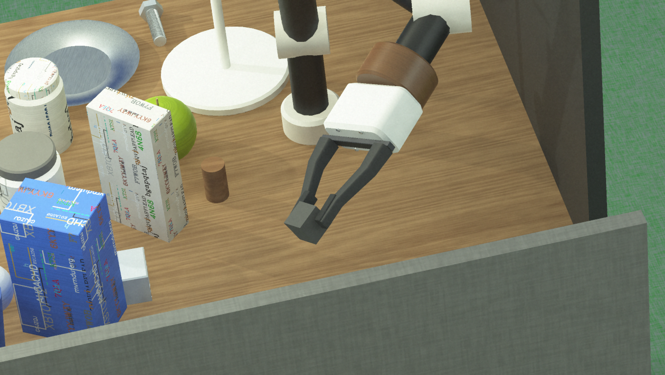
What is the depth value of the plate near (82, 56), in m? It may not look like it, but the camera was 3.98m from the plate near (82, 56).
3.98m
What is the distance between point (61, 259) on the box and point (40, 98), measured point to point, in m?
0.35m
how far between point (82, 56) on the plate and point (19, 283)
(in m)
0.53m
